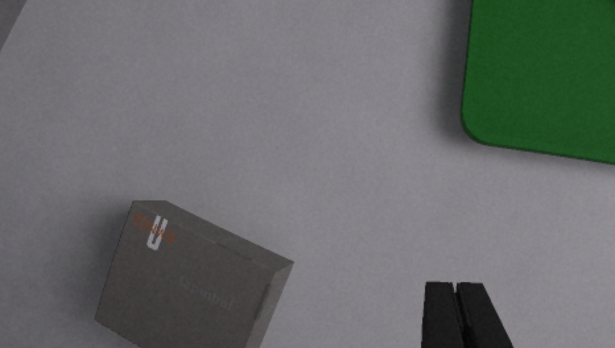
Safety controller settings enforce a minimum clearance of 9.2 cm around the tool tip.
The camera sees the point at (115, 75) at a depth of 24 cm.
